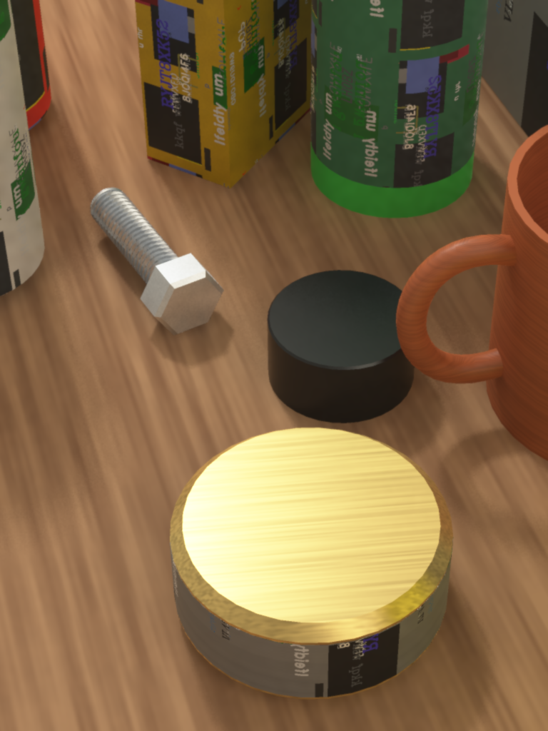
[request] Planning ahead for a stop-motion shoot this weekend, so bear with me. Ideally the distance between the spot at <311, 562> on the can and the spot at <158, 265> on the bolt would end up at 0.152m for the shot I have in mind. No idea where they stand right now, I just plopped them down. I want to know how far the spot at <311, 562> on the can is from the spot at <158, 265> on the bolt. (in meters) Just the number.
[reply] 0.158
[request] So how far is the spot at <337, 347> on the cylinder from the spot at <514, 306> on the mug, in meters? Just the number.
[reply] 0.063
